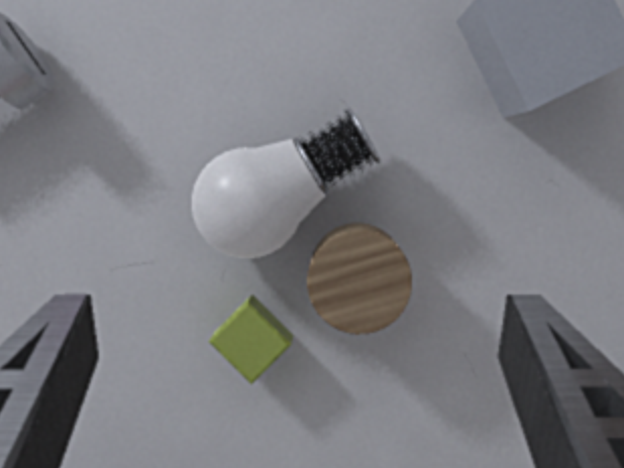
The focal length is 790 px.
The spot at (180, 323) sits 34 cm from the camera.
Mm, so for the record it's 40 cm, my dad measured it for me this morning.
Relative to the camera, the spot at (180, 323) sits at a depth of 40 cm.
